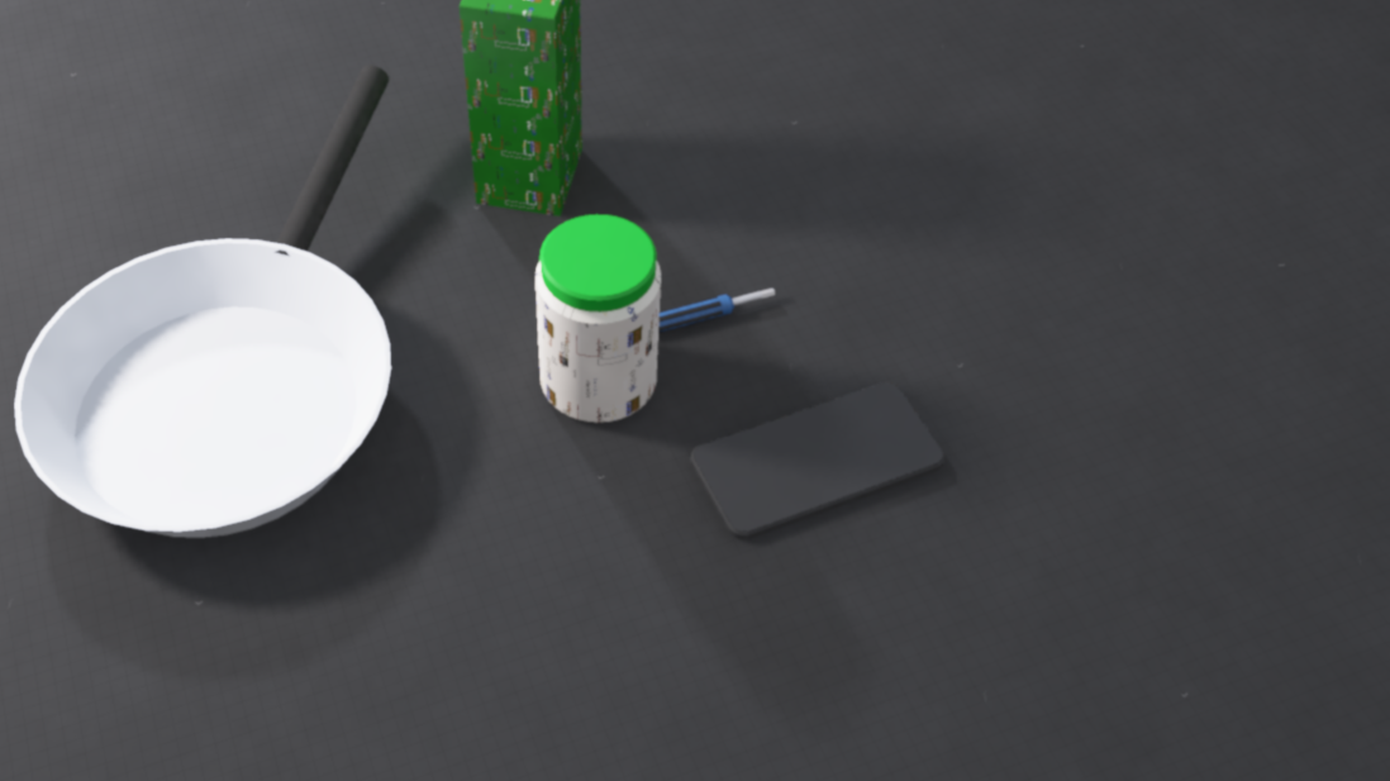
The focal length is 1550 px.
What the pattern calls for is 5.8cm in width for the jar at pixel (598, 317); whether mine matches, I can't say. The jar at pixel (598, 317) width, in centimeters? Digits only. 7.5
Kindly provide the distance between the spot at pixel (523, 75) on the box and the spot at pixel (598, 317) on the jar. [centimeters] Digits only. 20.5
